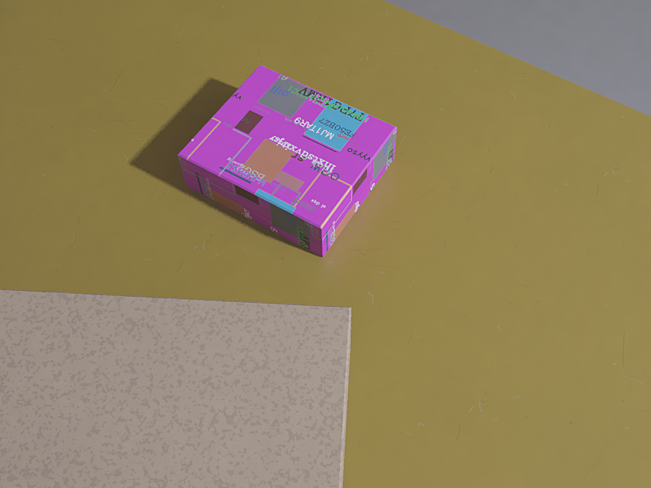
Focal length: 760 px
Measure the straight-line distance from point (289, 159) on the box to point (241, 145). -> 2.6 centimeters
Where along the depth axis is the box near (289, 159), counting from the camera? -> 38.6 centimeters
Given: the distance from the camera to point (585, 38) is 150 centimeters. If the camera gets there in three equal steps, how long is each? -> 50 centimeters
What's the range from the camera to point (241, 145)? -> 38 centimeters
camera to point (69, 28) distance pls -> 46.5 centimeters
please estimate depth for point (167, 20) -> 46.7 centimeters
